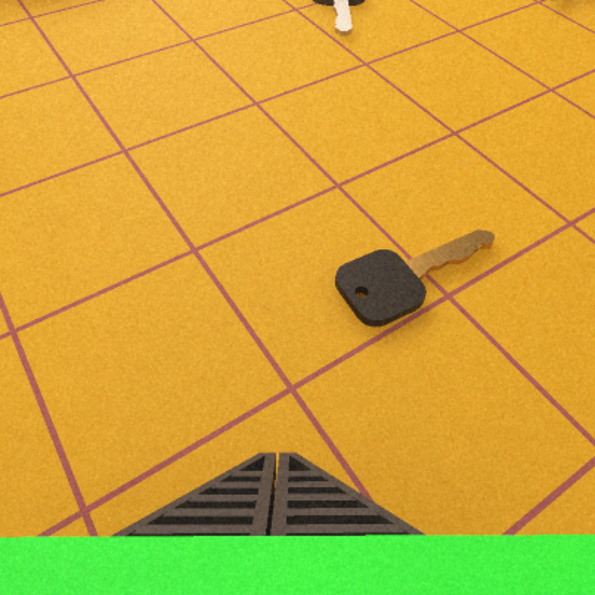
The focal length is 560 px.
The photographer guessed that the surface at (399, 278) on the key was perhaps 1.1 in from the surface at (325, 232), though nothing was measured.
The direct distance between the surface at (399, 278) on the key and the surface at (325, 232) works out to 1.2 in.
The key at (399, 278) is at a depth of 6.5 in.
